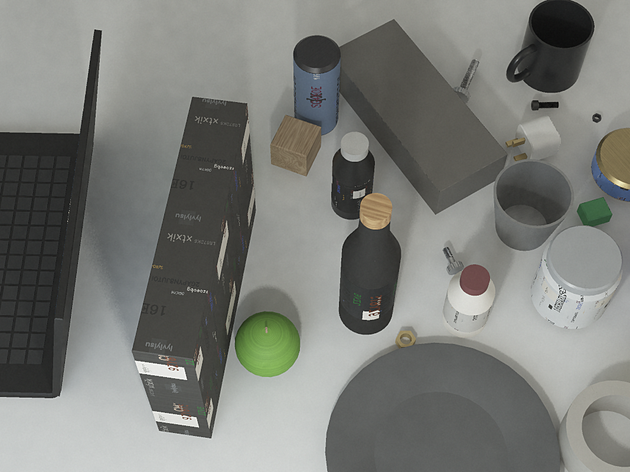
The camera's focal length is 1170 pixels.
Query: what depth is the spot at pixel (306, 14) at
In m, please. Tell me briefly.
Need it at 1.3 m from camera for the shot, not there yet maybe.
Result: That's 1.494 m.
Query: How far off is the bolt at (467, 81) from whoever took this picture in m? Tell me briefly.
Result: Somewhere near 1.426 m.
